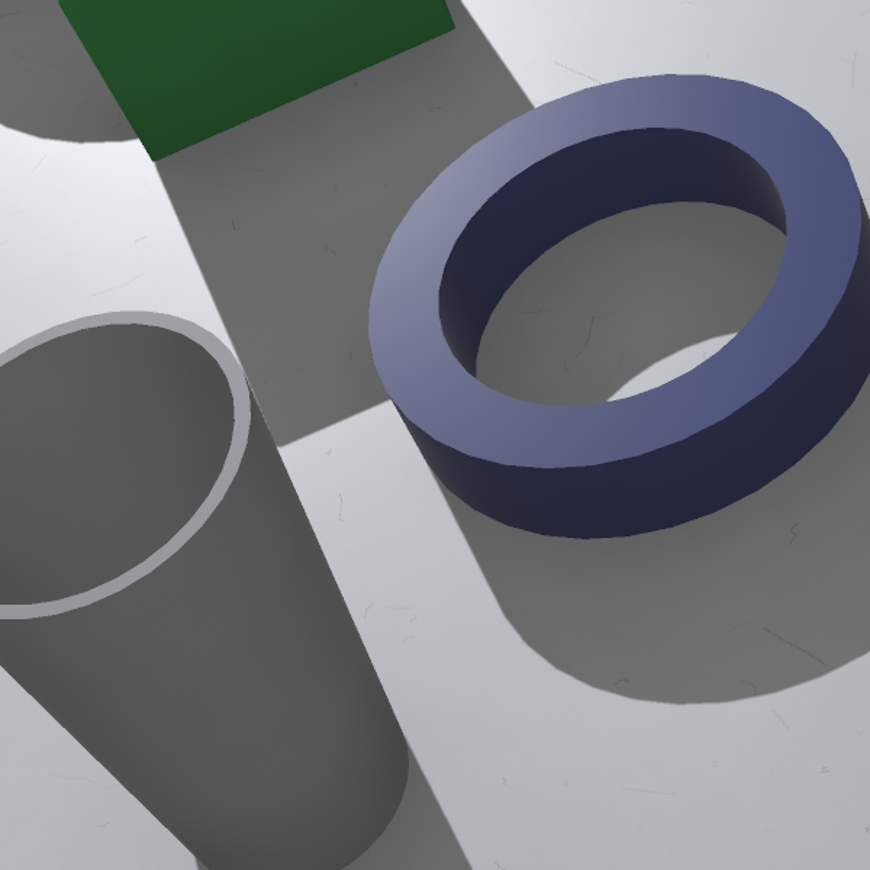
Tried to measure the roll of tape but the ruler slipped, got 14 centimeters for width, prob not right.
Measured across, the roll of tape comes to 10 centimeters.
